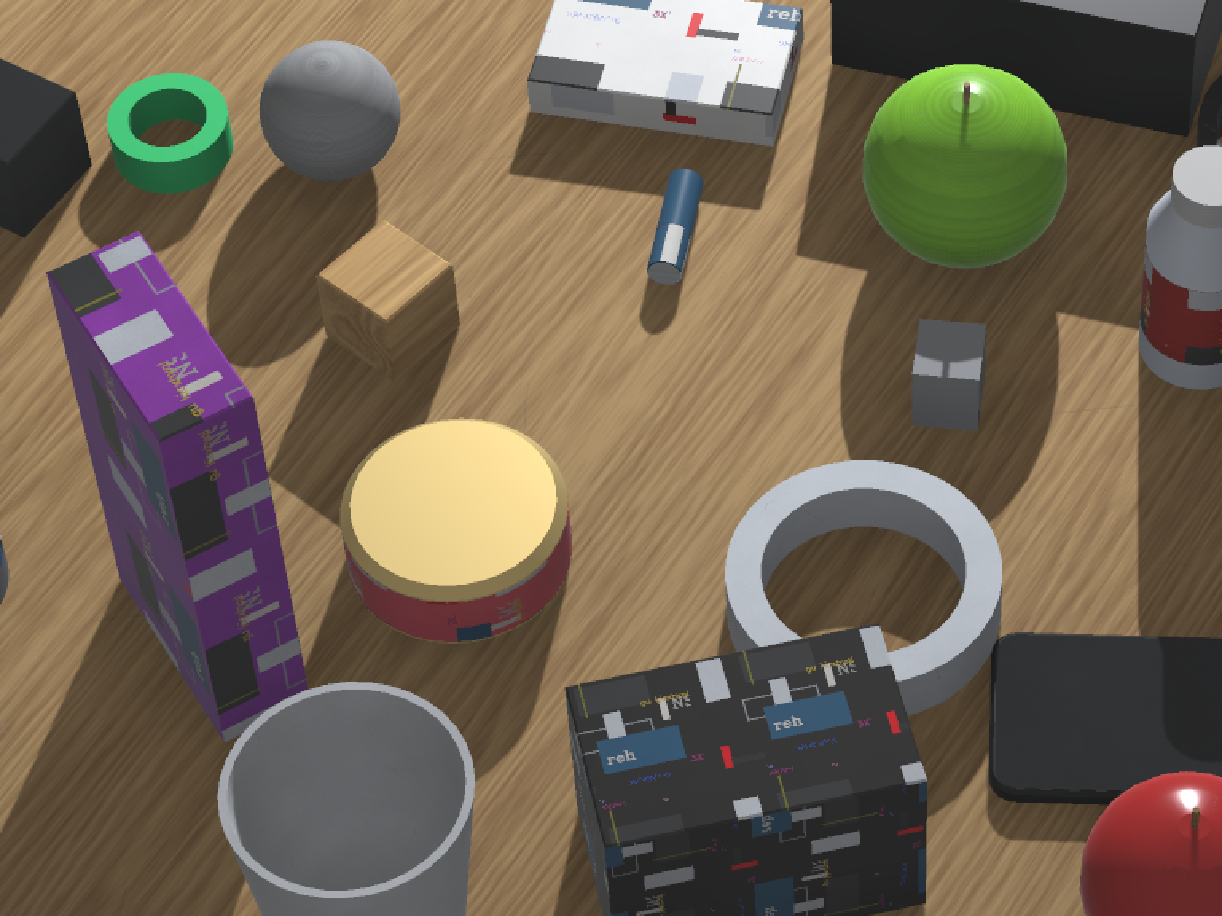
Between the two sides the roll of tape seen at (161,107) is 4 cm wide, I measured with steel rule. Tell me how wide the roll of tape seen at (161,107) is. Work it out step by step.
Actual size ≈ 4.0 cm, as given
Answer: 4.0 cm
